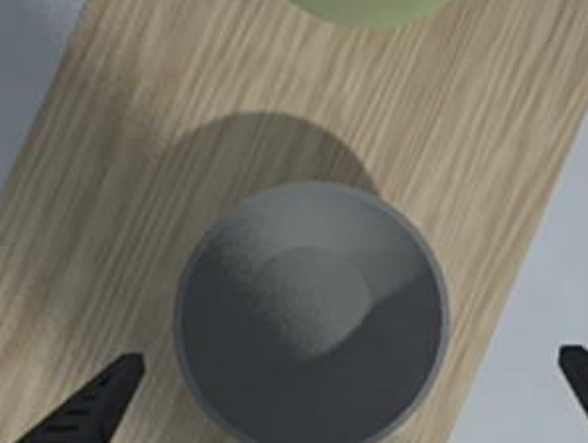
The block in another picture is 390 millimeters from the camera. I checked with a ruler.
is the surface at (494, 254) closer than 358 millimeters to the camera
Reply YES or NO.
YES

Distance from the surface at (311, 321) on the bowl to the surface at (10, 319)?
117 millimeters

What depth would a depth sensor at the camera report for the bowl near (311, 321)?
260 millimeters

